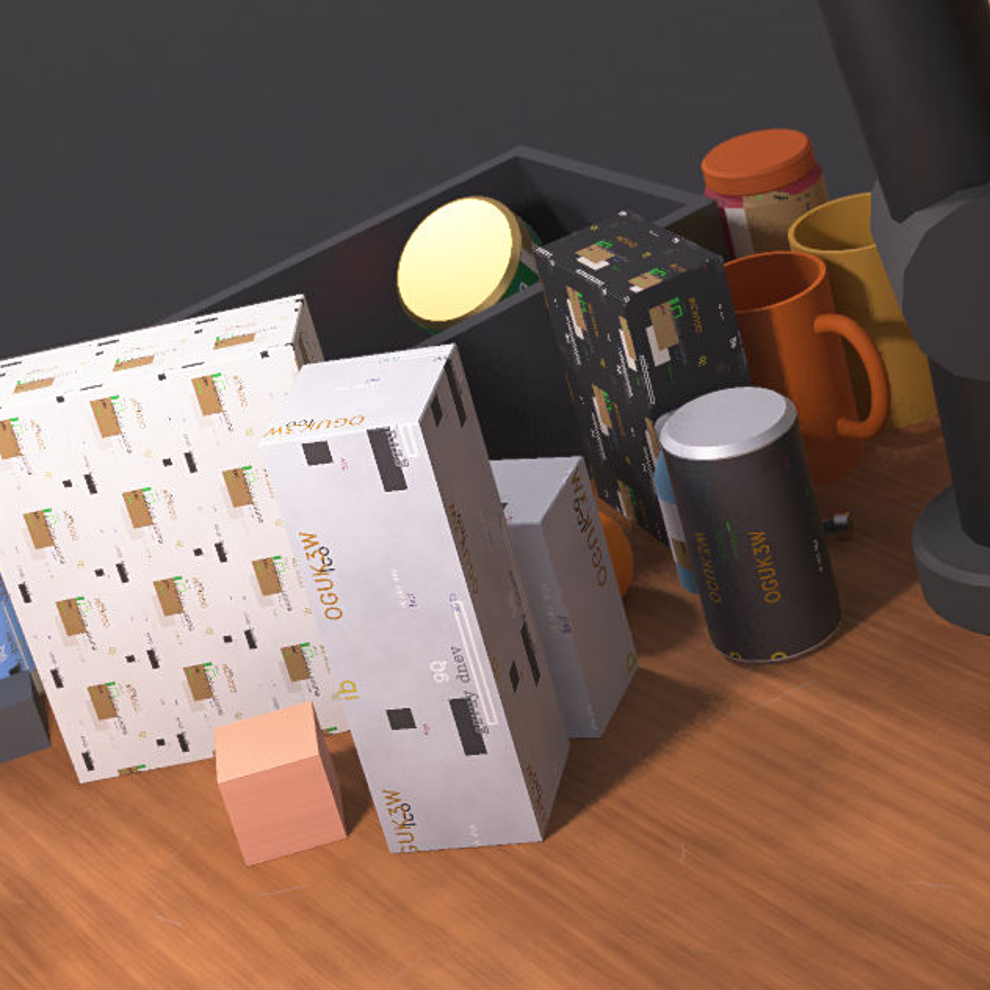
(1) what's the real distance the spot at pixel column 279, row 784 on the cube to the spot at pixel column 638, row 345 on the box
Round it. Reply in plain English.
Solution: They're about 29 cm apart.
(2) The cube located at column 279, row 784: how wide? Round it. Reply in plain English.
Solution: Something like 5 cm.
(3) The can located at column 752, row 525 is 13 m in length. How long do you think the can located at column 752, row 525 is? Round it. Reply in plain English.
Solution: Roughly 13 cm. The 13 m figure must have the wrong number or unit.
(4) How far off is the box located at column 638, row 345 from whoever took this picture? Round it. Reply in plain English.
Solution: 135 cm or so.
